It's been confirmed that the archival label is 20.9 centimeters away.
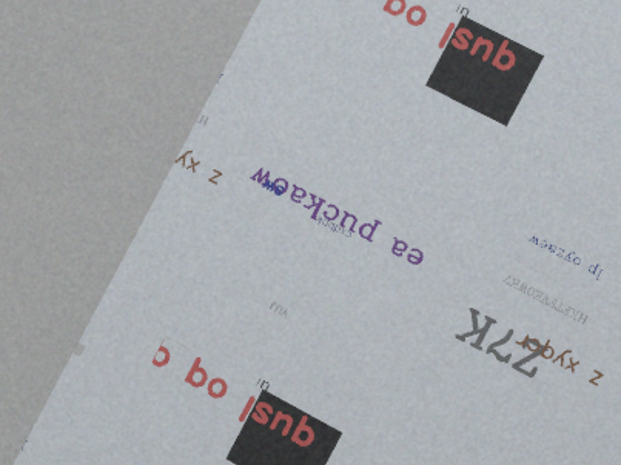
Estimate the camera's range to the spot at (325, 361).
20.3 centimeters.
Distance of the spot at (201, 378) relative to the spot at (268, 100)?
4.9 centimeters.
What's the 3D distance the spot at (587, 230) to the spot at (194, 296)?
6.7 centimeters.
